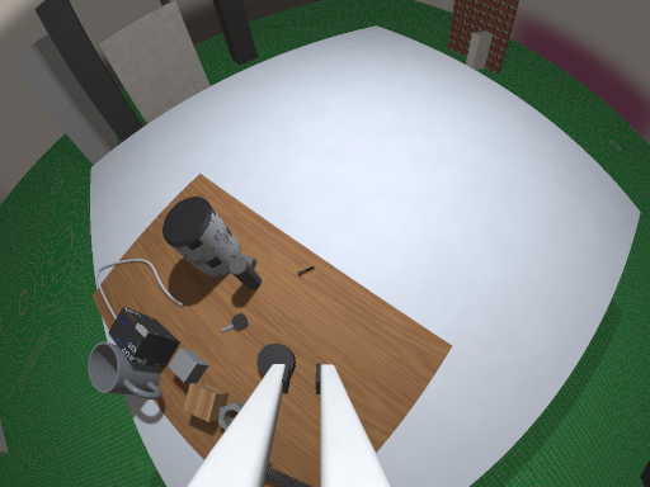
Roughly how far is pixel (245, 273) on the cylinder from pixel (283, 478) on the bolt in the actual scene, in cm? About 26.3 cm
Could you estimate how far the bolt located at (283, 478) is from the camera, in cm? About 24.4 cm
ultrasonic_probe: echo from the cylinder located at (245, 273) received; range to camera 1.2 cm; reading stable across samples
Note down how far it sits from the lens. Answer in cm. Roughly 33.4 cm. The 1.2 cm figure must have the wrong number or unit.
